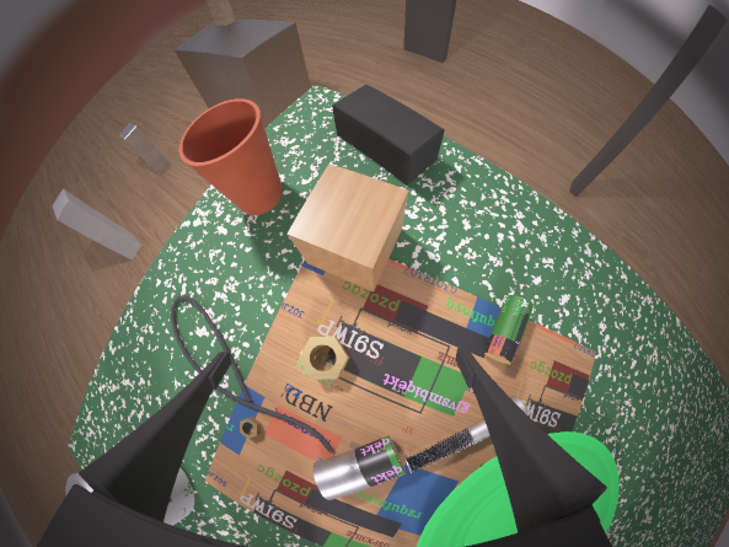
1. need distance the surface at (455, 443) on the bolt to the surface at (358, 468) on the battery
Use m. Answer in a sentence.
My estimate is 0.073 meters.
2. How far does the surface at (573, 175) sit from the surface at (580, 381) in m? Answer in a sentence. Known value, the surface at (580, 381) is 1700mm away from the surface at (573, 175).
It comes to 1.7 meters.
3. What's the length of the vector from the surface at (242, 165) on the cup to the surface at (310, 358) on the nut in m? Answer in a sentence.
I get 0.153 meters.
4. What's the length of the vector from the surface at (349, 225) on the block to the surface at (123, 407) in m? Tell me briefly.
0.308 meters
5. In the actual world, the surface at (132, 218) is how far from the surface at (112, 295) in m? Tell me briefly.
0.502 meters
